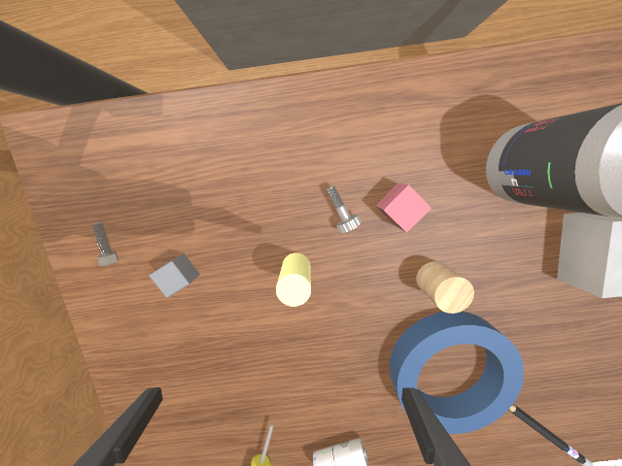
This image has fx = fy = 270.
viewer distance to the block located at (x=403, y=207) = 204 mm.
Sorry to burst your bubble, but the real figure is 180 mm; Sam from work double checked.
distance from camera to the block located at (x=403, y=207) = 180 mm.
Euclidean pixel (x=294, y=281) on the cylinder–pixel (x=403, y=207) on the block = 86 mm.
